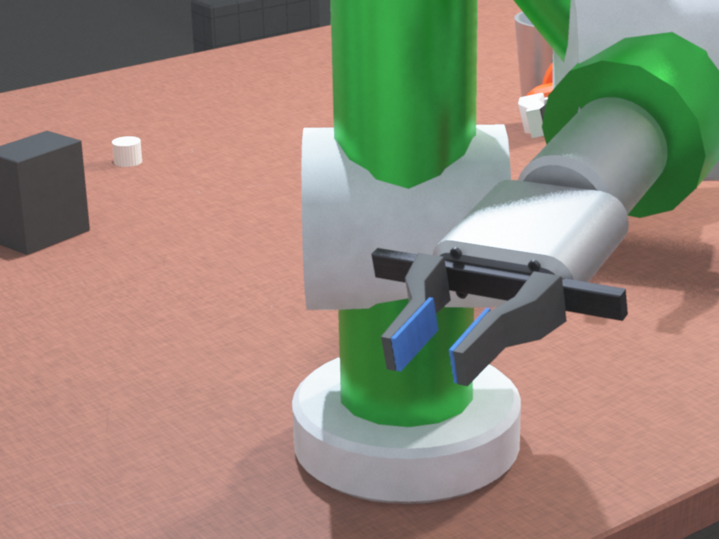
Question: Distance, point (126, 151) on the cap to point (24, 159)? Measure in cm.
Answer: 20.7 centimeters.

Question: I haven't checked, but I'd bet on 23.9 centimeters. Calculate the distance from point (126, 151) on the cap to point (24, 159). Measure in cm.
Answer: 20.7 centimeters.

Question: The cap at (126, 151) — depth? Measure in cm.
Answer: 135.3 centimeters.

